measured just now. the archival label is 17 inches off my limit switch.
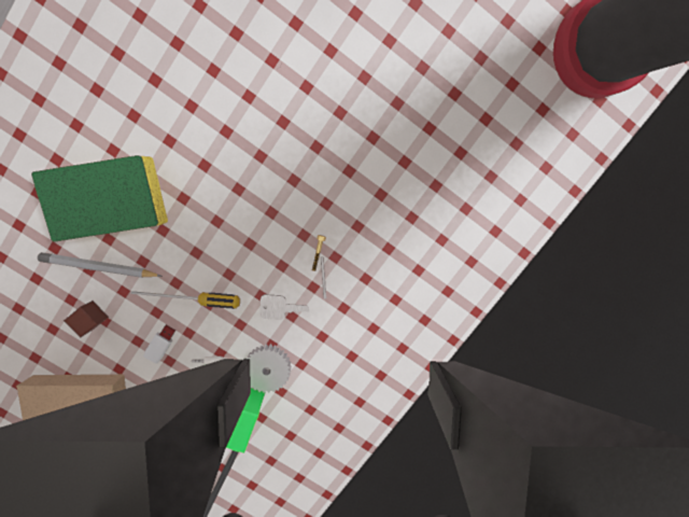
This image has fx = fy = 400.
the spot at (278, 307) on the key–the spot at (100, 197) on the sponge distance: 7.5 inches
